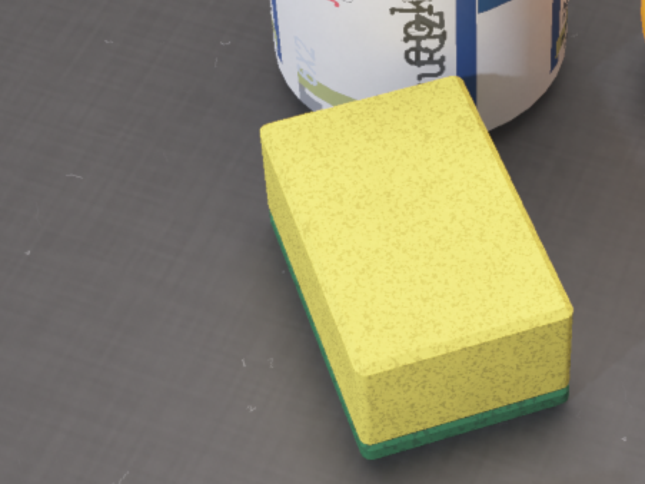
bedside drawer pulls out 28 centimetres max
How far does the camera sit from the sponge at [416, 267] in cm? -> About 57 centimetres
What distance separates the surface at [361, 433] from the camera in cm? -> About 58 centimetres
